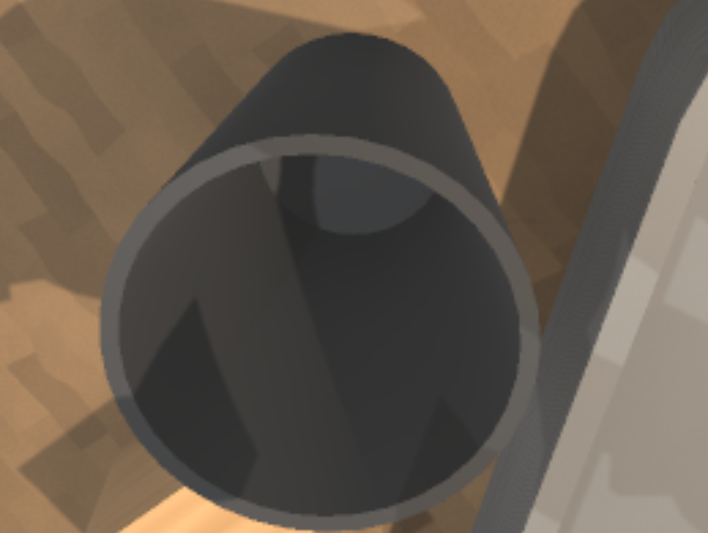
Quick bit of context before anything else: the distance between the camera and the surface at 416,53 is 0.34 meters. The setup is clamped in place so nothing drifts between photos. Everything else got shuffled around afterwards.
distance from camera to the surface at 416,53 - 0.34 meters
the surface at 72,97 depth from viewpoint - 0.349 meters
